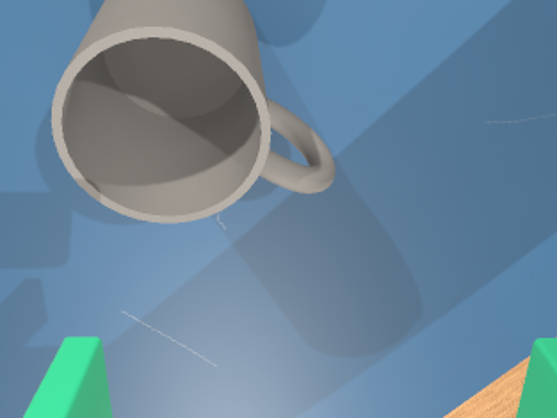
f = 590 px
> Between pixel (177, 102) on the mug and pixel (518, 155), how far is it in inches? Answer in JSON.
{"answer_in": 6.5}
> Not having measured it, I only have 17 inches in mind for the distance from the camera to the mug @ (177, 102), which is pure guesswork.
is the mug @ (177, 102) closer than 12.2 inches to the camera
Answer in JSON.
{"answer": true}
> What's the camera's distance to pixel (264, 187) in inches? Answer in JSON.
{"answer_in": 11.3}
